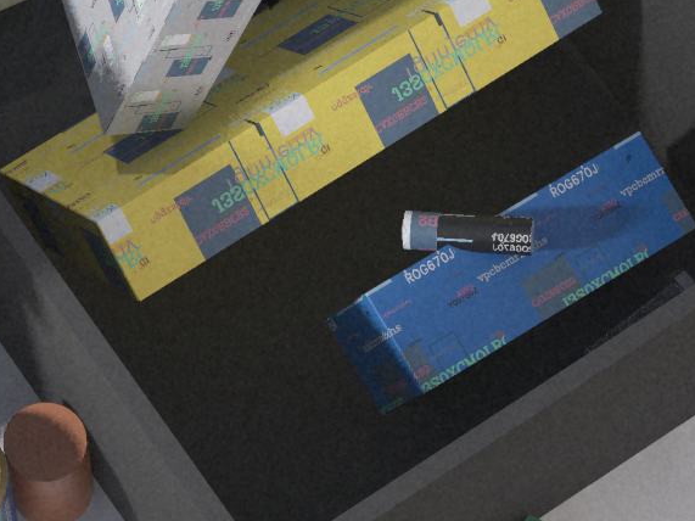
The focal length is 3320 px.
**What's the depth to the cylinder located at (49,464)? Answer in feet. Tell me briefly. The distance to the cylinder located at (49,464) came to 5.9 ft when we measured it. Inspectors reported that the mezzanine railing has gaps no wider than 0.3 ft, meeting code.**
5.9 ft, as you mentioned.

